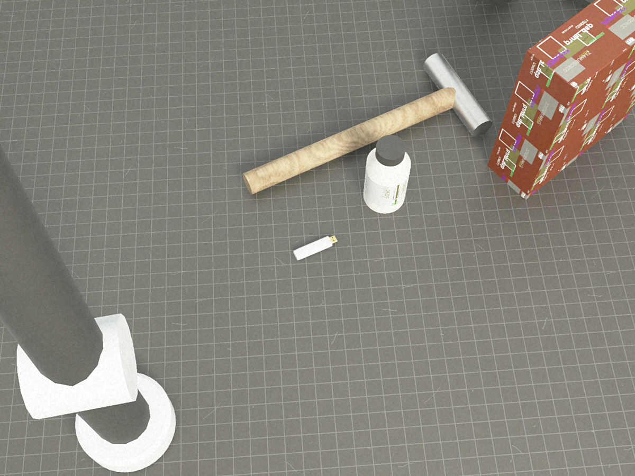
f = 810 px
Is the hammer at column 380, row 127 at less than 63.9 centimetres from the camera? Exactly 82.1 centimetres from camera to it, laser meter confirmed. No
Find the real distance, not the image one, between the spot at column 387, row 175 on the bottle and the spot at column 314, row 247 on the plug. 10 centimetres
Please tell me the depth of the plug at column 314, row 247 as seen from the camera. 77.5 centimetres
